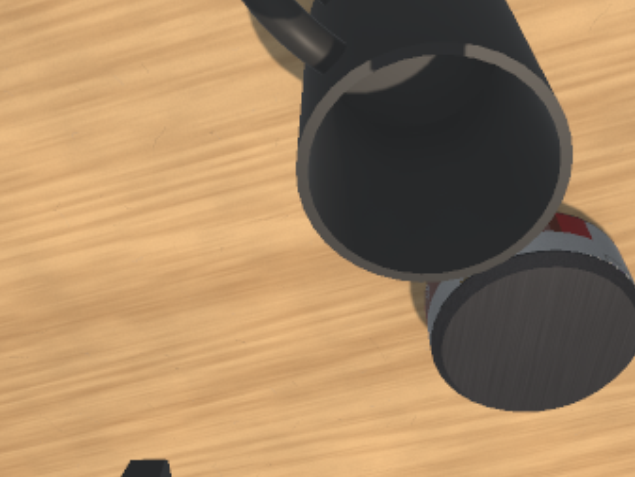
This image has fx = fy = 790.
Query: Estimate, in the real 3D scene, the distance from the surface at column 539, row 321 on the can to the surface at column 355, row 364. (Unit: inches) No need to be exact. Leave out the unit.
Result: 4
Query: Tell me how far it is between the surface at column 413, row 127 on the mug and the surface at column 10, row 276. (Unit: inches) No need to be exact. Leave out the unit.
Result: 7
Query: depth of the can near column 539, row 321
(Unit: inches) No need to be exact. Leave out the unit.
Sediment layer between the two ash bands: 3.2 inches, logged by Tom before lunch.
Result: 12
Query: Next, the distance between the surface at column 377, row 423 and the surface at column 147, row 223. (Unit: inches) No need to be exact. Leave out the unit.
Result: 6
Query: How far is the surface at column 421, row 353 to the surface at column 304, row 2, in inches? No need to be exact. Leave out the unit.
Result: 7
